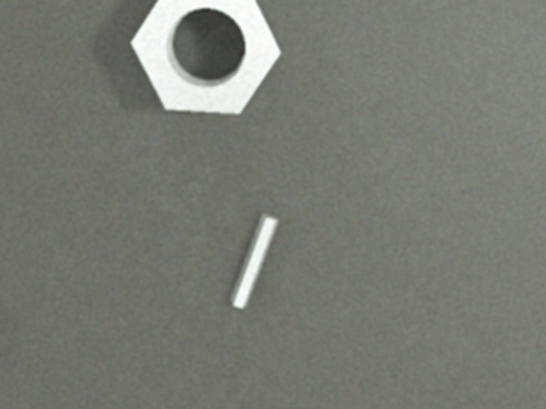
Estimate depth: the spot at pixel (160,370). Approx. 27.8 centimeters.
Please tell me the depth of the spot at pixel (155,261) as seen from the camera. Approx. 26.8 centimeters.
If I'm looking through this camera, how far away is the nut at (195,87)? Approx. 23.3 centimeters.
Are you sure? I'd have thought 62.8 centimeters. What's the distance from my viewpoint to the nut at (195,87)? Approx. 23.3 centimeters.
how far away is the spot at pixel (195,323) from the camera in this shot Approx. 27.4 centimeters.
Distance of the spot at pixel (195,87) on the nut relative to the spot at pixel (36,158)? Approx. 6.3 centimeters.
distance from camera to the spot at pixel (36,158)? Approx. 25.7 centimeters.
